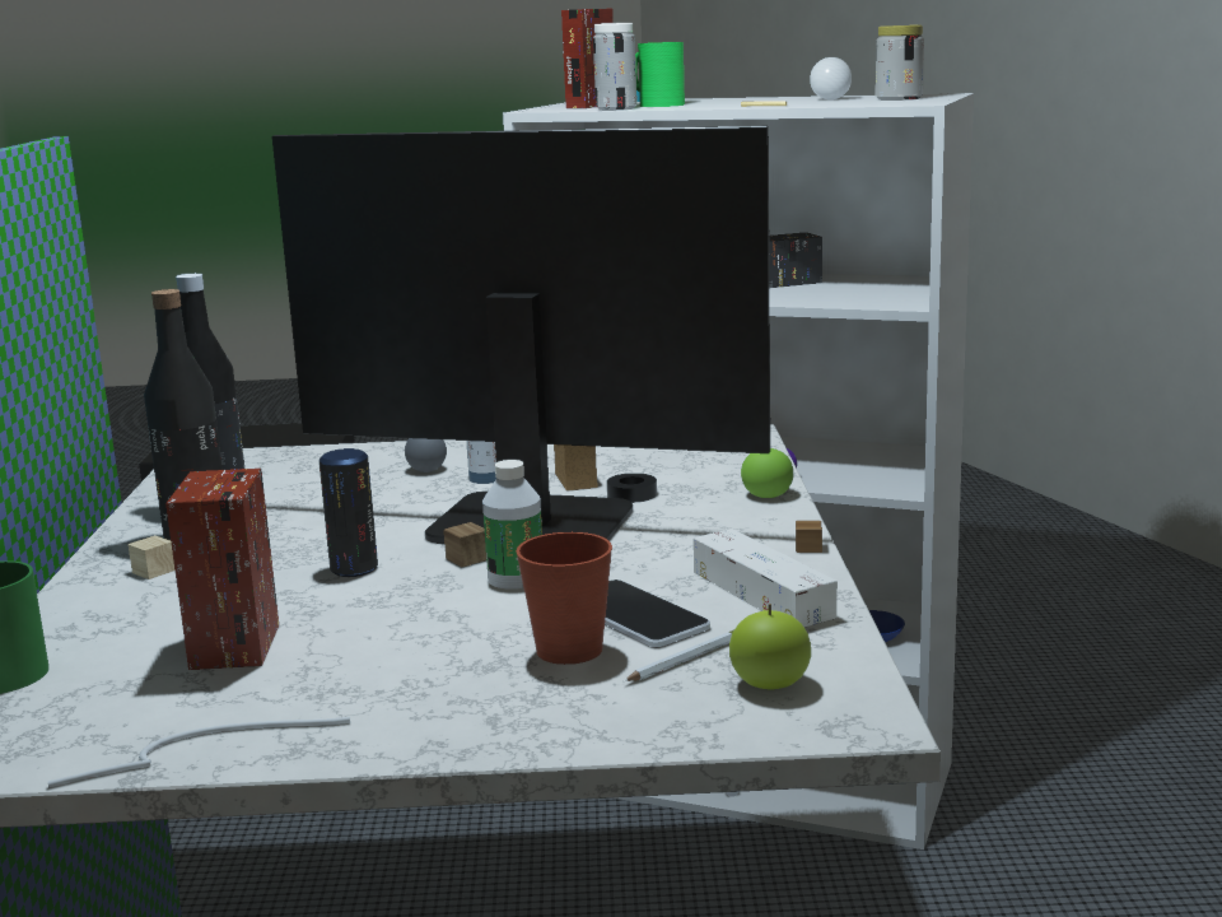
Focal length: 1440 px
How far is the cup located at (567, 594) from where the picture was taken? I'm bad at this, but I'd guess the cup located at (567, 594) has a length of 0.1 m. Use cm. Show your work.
Actual span ≈ 12.8 cm
Edges: (564, 533), (564, 664)
Span in pixels = 664 - 533 = 131 px
Depth = focal length * actual span / span in pixels = 1440 * 12.8 / 131 = 140.7 cm
